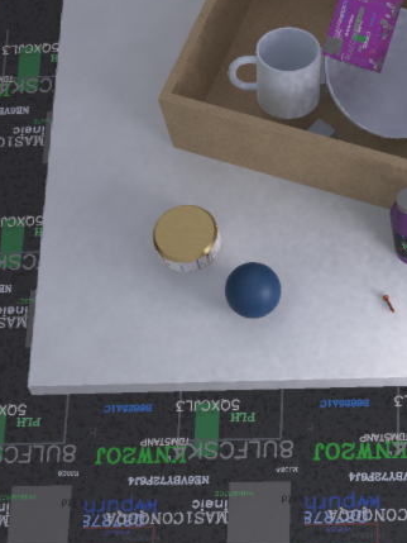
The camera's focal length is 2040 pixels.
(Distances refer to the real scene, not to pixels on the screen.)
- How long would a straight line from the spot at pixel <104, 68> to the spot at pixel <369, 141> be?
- 0.39 m.
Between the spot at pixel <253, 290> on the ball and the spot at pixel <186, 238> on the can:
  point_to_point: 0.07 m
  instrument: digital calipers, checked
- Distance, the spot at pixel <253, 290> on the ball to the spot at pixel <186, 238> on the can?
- 0.07 m.
